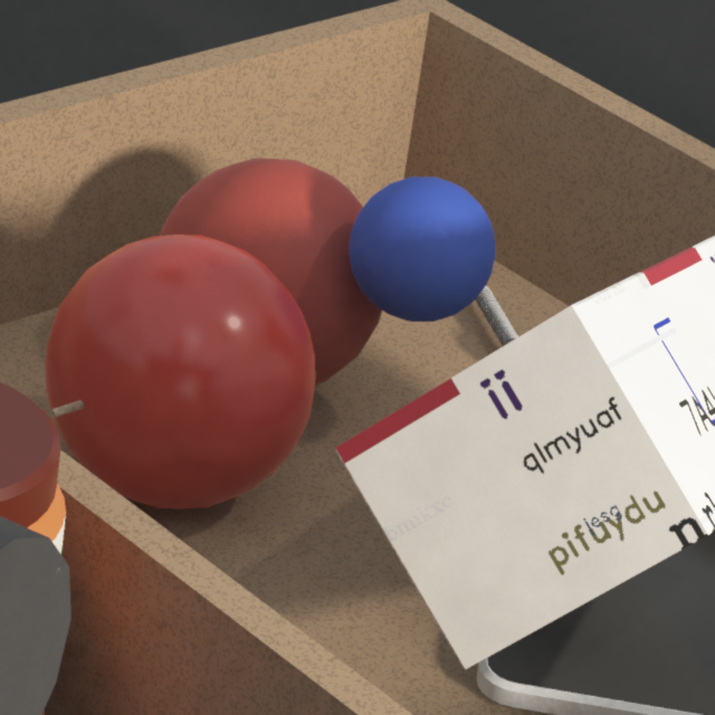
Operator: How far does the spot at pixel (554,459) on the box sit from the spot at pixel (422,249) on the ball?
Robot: Straight line: 15.2 cm.
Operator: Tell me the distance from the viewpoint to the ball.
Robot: Its depth is about 97.4 cm.
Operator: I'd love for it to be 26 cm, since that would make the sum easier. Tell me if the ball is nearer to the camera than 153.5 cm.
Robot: Yes
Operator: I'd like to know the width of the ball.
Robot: Approximately 4.2 cm.
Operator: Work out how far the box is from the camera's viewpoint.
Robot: Around 83.5 cm.
